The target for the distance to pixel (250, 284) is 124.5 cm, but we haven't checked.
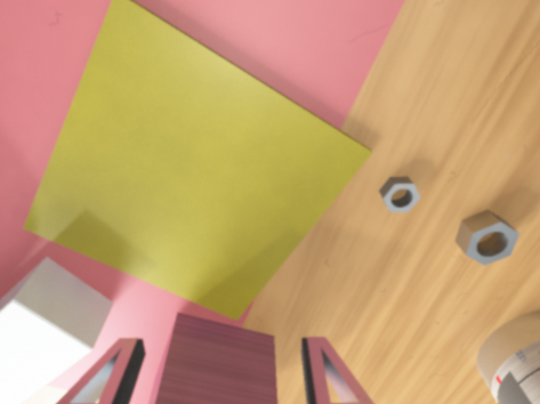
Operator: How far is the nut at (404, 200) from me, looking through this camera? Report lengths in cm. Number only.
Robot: 15.6
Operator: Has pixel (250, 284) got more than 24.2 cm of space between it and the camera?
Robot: no
